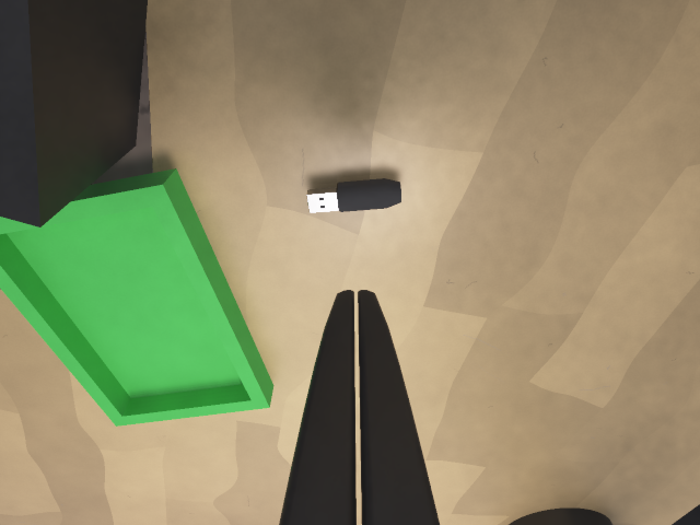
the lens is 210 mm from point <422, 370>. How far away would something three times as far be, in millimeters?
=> 630 mm
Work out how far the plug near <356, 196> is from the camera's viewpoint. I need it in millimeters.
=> 146 mm
